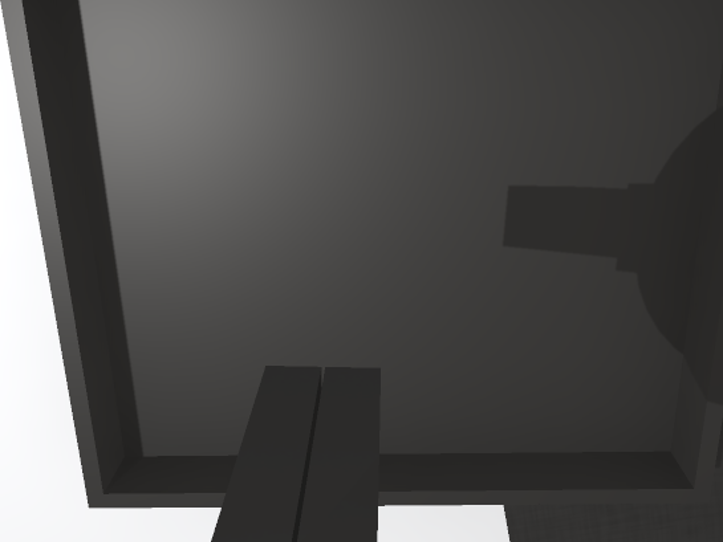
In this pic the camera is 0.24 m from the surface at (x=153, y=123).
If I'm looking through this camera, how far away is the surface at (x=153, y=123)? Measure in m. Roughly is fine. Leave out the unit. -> 0.24
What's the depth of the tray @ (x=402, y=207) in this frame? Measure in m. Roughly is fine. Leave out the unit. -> 0.25
